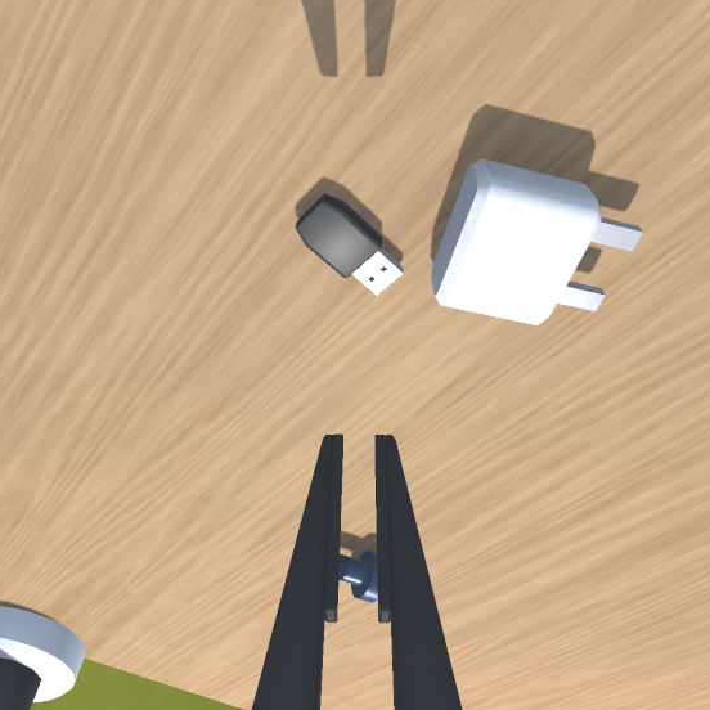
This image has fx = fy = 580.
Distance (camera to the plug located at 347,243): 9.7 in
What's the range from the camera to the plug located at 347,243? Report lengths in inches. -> 9.7 in
